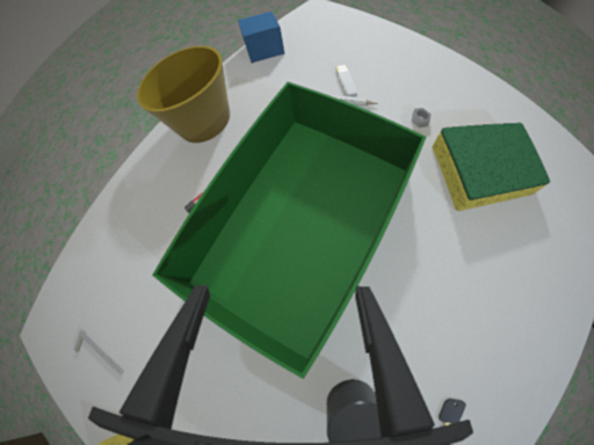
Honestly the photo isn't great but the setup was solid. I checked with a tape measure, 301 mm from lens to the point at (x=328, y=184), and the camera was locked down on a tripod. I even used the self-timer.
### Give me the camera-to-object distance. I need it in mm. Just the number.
301

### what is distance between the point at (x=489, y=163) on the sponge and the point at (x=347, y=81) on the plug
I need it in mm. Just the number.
207

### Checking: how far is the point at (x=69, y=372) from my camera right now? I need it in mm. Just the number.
260

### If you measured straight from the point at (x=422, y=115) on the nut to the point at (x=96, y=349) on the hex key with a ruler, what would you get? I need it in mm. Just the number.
508

